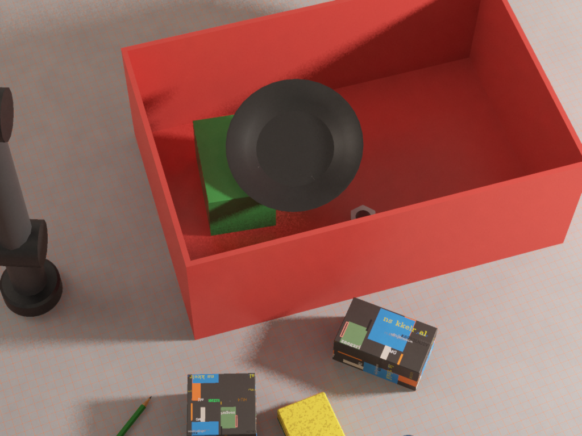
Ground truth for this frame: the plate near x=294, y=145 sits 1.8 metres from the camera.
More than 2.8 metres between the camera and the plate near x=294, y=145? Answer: no
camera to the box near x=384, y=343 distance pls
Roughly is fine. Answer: 1.7 metres
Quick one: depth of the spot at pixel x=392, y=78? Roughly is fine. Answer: 2 metres
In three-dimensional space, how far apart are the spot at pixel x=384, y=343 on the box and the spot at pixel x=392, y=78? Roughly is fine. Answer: 0.5 metres
